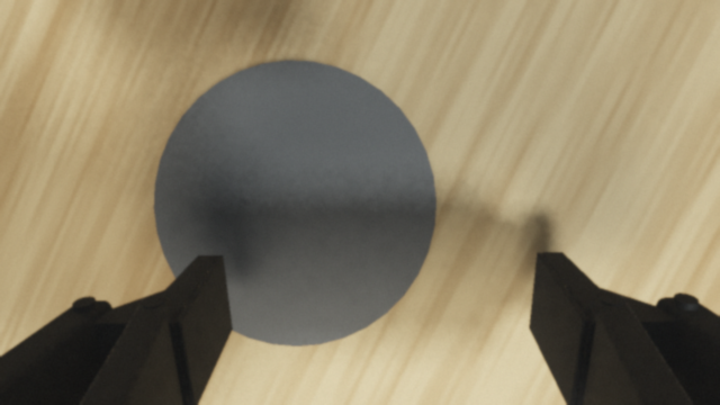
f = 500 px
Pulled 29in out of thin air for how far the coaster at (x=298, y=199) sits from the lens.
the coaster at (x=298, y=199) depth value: 6in
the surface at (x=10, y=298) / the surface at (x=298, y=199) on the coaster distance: 4in
